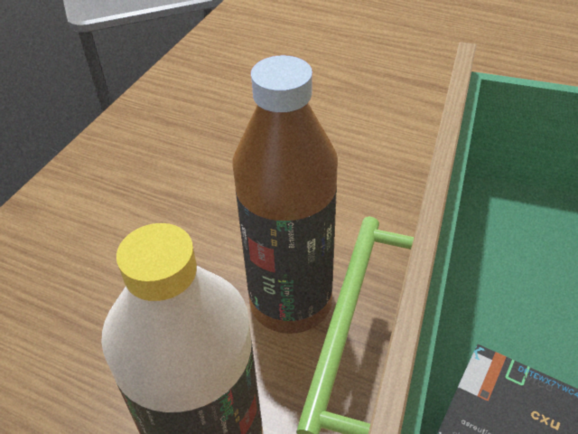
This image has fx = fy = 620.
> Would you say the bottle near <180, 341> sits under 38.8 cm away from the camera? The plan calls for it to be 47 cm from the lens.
Yes
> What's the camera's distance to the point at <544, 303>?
Approximately 41.5 cm
